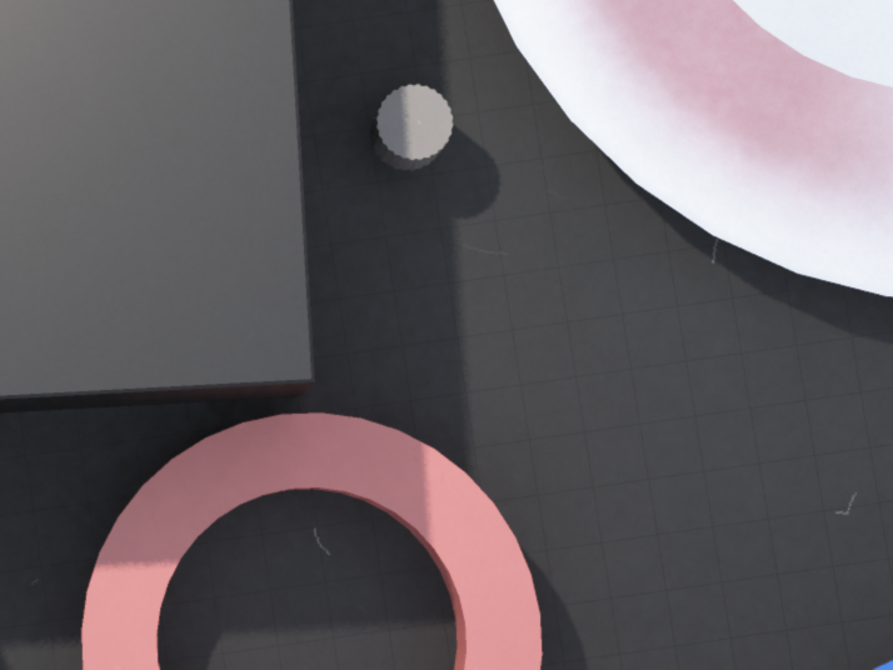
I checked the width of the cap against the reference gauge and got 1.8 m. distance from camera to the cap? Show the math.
1.8 m can't be right, so I'll go by the picture.
Physical size: about 1.8 cm
Edge pixels: (378, 110), (444, 143)
Apparent size = sqrt((444 - 378)^2 + (143 - 110)^2) = 74 px
Focal length: about 3050 px
Distance from the camera = focal length * physical size / apparent size = 3050 * 1.8 / 74 = 74.2 cm
